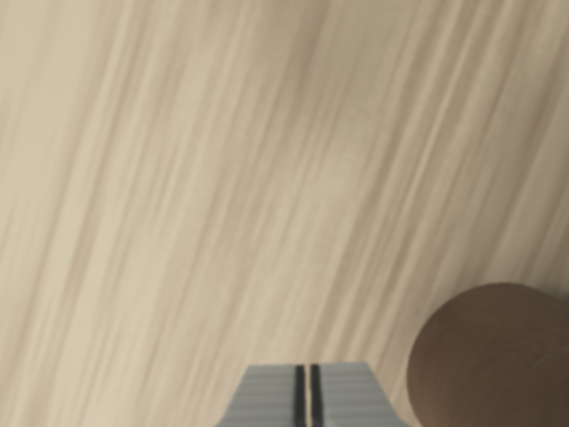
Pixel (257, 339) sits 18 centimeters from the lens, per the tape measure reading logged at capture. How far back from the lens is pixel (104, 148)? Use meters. 0.17
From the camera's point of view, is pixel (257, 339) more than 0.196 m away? No
